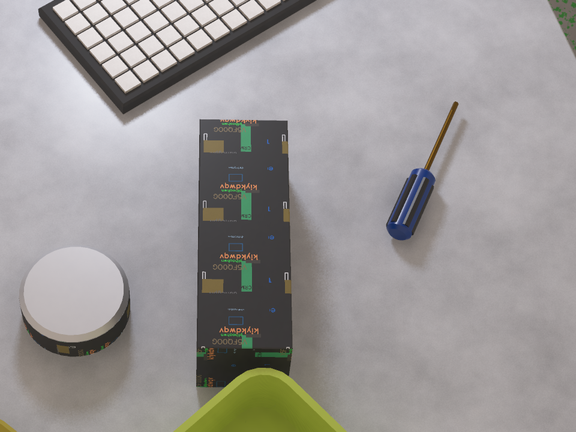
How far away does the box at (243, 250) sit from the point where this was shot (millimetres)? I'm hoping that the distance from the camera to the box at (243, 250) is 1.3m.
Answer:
1157 mm.
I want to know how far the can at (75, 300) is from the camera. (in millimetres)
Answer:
1168 mm.
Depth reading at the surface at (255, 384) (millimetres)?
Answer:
1130 mm.
